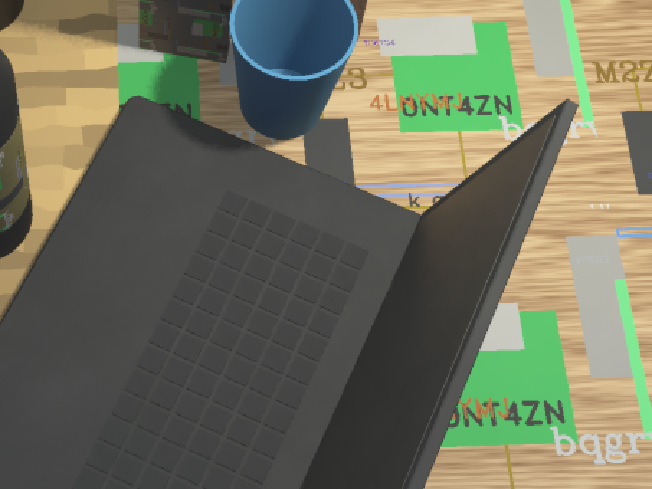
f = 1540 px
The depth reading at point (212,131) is 113.1cm.
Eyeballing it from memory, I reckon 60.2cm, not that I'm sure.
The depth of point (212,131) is 113.1cm.
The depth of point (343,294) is 108.7cm.
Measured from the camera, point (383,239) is 110.9cm away.
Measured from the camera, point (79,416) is 102.9cm away.
